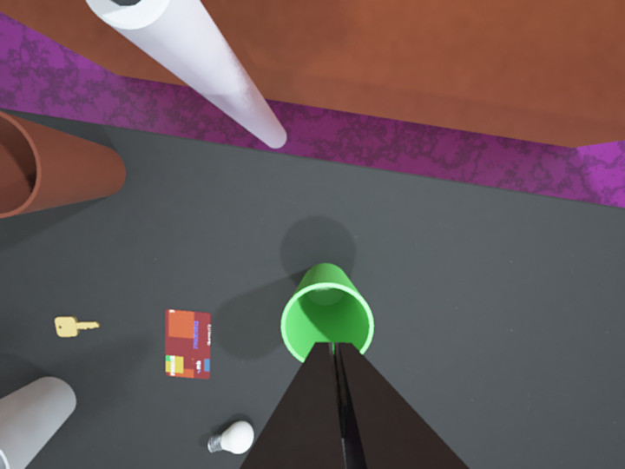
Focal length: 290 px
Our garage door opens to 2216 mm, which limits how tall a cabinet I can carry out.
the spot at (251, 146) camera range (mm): 1192
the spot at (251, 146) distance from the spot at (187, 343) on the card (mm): 977
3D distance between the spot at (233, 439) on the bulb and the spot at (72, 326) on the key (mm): 232
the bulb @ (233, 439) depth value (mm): 340
